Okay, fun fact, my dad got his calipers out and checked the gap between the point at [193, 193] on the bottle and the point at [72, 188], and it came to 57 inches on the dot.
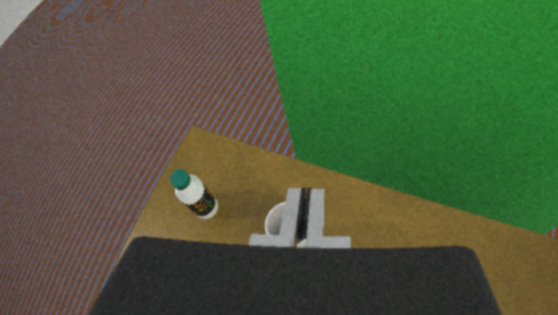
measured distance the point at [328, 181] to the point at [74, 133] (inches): 69
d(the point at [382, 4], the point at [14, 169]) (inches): 86
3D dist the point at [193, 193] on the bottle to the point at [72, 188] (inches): 57
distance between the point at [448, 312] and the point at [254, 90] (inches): 63
